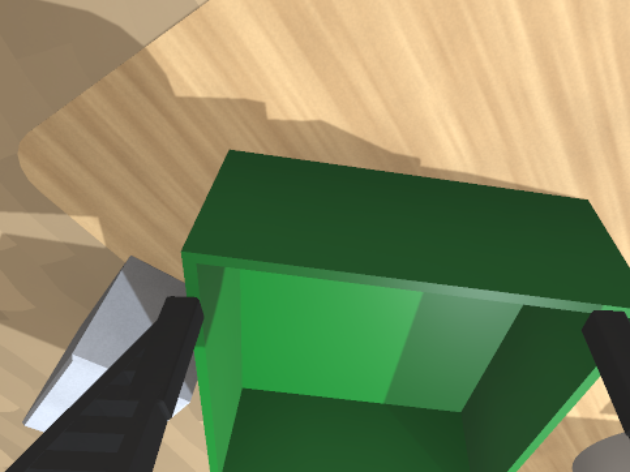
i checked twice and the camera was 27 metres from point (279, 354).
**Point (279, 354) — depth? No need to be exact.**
About 0.2 metres, going by the photo. Is 27 metres a typo?

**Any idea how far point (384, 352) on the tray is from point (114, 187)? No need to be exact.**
about 0.12 metres

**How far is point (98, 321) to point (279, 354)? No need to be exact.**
about 0.08 metres

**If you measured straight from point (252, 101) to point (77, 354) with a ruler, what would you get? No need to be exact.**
about 0.09 metres

